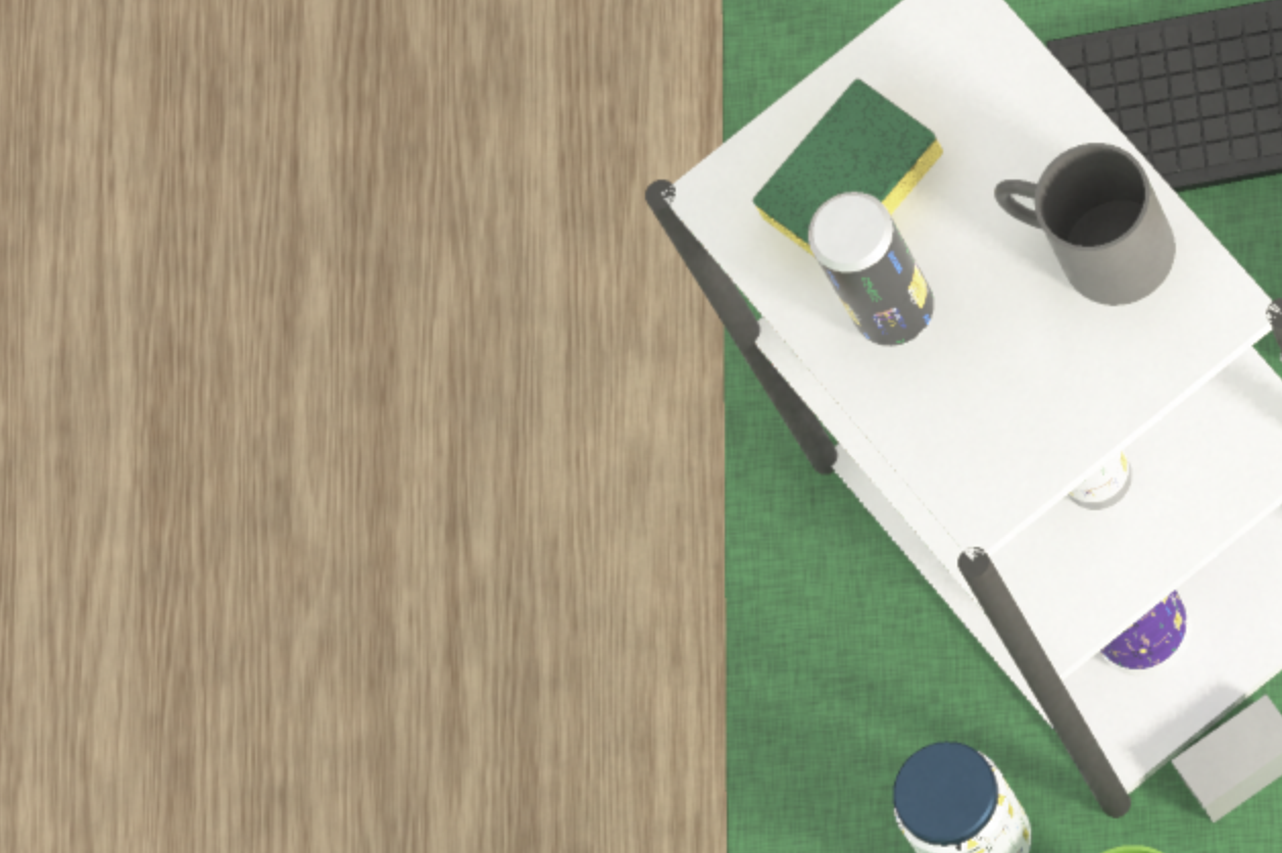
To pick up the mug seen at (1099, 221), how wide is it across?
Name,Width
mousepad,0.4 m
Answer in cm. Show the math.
Distance from the camera ≈ 461.3 cm
Endpoints: (1050, 163), (1160, 284)
Span in the image = √((1160 − 1050)² + (284 − 163)²) = 164 px
Focal length ≈ 7400 px
Physical span = distance from the camera × span in the image / focal length = 461.3 × 164 / 7400 = 10.2 cm
